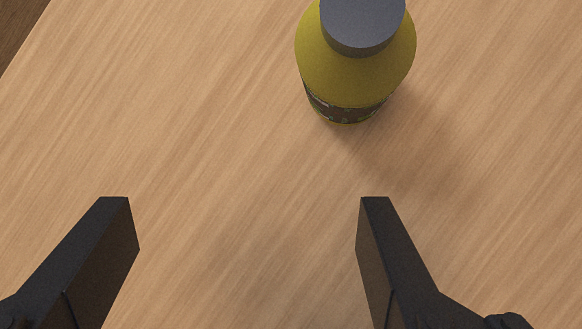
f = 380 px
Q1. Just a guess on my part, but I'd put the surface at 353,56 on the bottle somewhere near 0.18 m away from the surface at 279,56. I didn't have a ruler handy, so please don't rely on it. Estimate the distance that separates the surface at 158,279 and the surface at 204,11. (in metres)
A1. Around 0.2 m

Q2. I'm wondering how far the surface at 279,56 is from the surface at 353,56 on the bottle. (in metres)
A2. Around 0.14 m

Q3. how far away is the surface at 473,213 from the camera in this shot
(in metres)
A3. Around 0.25 m

